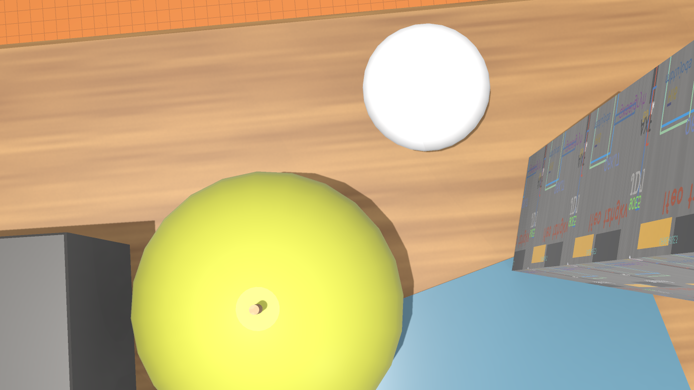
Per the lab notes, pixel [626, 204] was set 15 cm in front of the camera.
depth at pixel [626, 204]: 15 cm
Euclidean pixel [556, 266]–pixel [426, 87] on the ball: 5.2 cm
